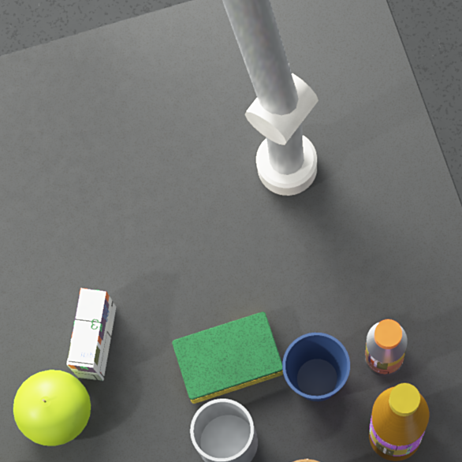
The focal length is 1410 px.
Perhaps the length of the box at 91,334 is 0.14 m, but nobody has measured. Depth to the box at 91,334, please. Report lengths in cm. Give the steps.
Real span: about 10.2 cm
Edge pixels: (84, 378), (99, 291)
Span in pixels = sqrt((99 - 84)^2 + (378 - 291)^2) = 88 px
Distance from the camera = focal length * real span / span in pixels = 1410 * 10.2 / 88 = 163.4 cm
